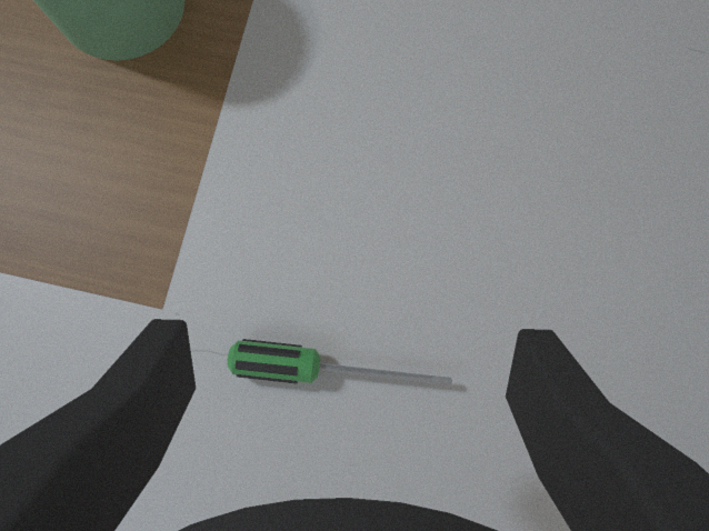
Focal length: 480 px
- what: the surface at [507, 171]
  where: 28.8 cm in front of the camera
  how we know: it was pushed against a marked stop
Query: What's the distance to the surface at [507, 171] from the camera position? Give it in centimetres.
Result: 28.8 cm
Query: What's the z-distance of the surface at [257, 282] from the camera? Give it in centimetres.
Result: 27.3 cm
